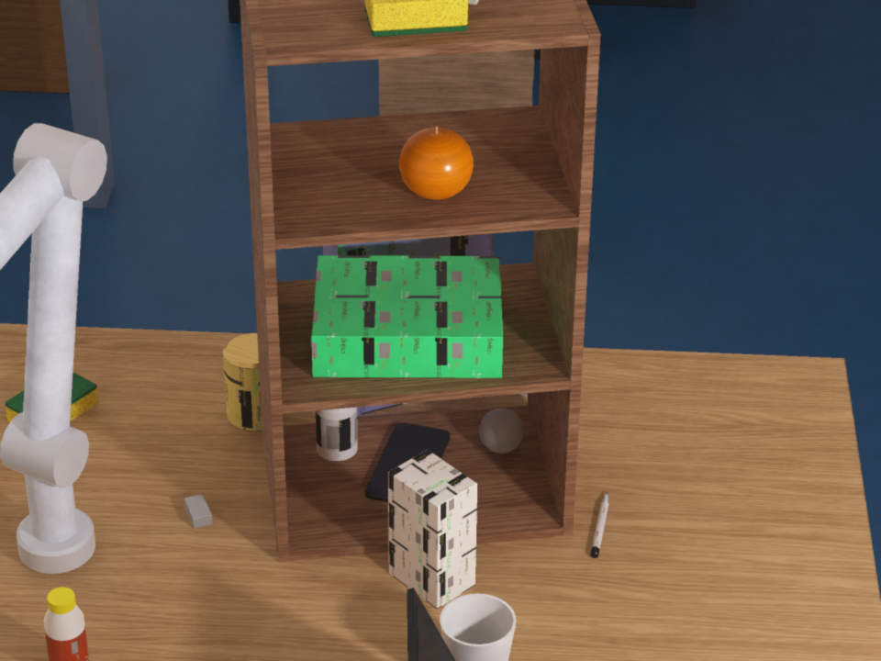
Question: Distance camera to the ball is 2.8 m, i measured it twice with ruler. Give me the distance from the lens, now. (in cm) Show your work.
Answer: Depth: about 280.0 cm, as given
No estimate is needed, so the answer is 280.0 cm.
